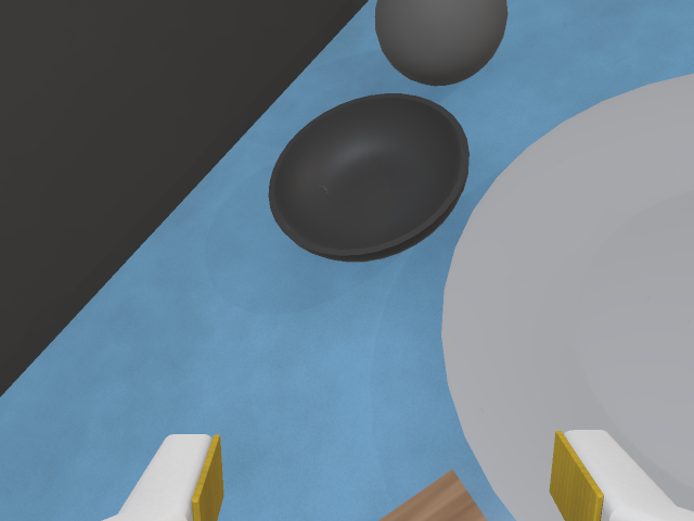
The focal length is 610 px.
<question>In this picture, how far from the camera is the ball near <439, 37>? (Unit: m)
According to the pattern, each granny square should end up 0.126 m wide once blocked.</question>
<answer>0.286</answer>
